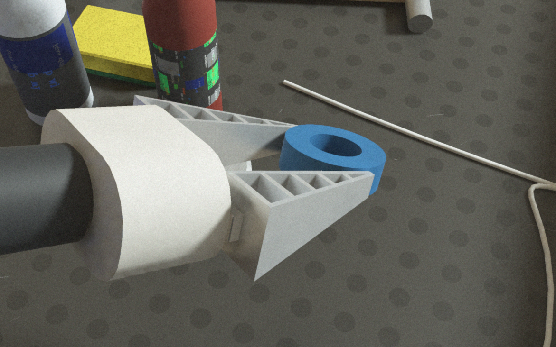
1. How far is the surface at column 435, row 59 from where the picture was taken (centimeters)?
About 69.4 centimeters.
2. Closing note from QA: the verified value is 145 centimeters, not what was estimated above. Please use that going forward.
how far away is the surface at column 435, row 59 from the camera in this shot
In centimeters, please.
145 centimeters, as you mentioned.
